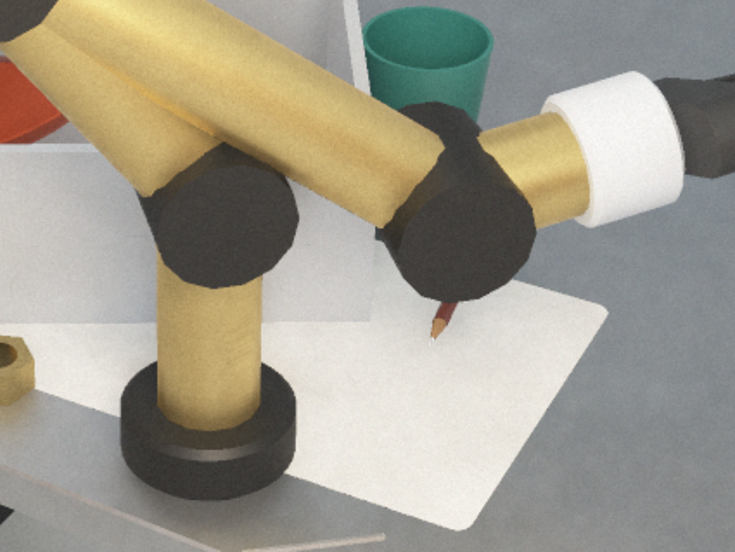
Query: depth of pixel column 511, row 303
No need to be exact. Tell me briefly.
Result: Pixel column 511, row 303 is at a depth of 144 centimeters.
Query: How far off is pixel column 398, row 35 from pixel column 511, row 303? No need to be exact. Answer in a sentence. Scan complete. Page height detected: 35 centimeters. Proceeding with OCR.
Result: The segment joining pixel column 511, row 303 and pixel column 398, row 35 has a length of 19 centimeters.
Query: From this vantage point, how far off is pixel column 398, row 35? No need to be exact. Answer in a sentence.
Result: Along the camera's viewing axis, pixel column 398, row 35 is 151 centimeters out.
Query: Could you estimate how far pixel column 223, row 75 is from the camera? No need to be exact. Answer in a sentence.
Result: The distance between the lens and pixel column 223, row 75 is 114 centimeters.
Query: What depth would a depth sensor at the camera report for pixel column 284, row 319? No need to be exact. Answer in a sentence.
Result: Relative to the camera, pixel column 284, row 319 sits at a depth of 141 centimeters.
